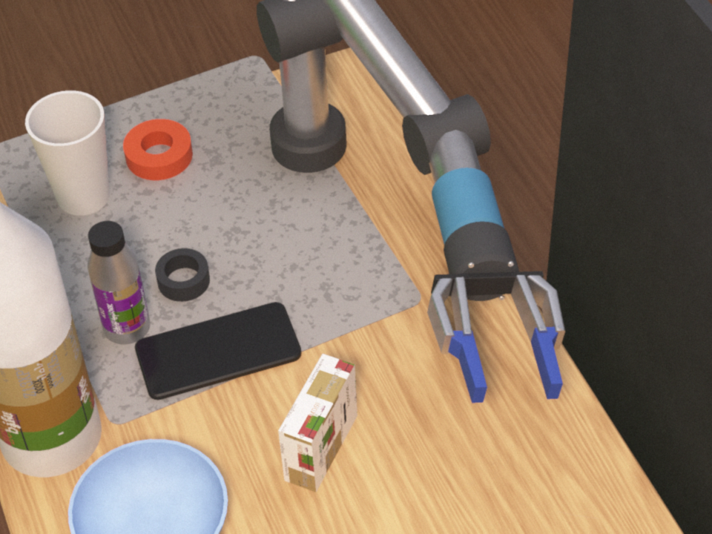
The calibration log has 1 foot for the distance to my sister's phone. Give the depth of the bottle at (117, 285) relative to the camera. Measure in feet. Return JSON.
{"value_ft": 4.5}

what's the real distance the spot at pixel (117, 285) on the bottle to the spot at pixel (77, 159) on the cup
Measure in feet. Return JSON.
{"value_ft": 0.5}

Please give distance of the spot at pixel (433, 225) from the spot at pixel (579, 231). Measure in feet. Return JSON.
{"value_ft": 1.7}

